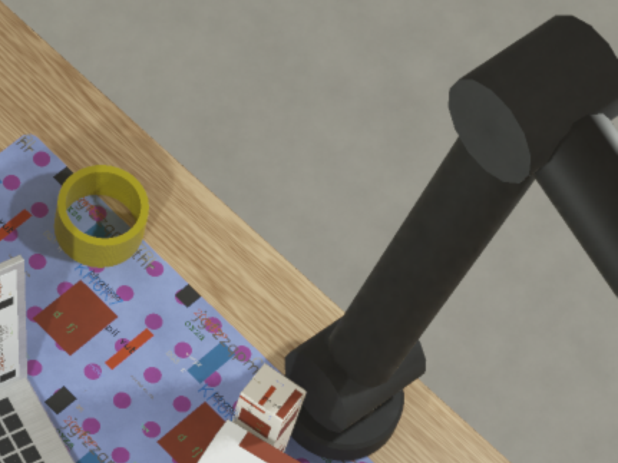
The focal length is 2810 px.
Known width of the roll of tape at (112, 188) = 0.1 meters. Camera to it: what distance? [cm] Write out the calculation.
True span ≈ 10.0 cm (as stated)
Endpoints: (56, 207), (146, 225)
Apparent span = sqrt((146 - 56)^2 + (225 - 207)^2) = 92 px
Depth = focal length * true span / apparent span = 2810 * 10.0 / 92 = 305.4 cm
